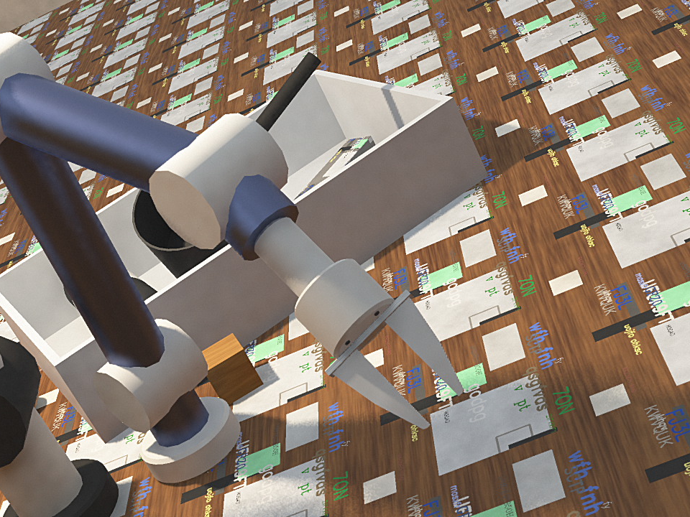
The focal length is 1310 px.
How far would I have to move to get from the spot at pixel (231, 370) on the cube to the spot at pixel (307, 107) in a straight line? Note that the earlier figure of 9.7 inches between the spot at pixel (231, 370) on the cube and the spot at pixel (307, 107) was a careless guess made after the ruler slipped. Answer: My estimate is 25 inches.
